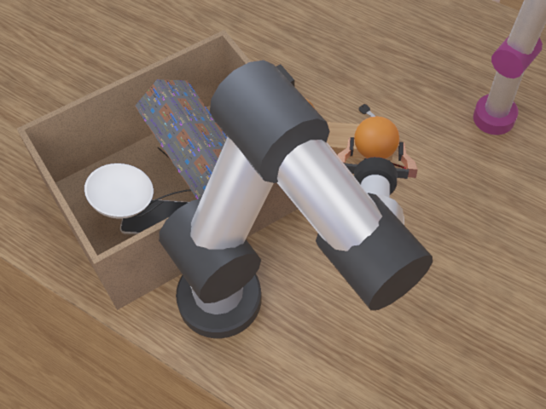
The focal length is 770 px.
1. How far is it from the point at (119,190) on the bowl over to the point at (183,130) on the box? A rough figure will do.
approximately 19 centimeters
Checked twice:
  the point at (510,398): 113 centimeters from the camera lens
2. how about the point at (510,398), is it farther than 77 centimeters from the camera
yes
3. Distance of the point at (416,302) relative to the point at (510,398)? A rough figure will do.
approximately 20 centimeters
